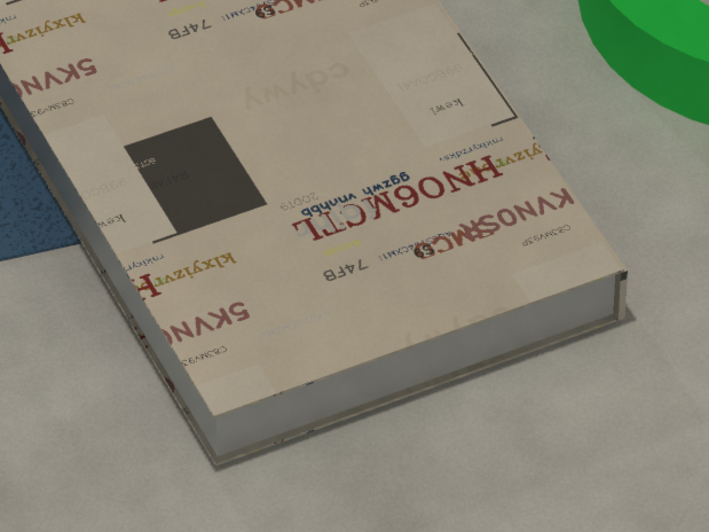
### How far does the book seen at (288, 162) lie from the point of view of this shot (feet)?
4.4

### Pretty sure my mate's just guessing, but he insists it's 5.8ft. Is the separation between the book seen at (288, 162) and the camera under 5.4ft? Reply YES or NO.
YES.

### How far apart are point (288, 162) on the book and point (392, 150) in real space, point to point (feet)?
0.1

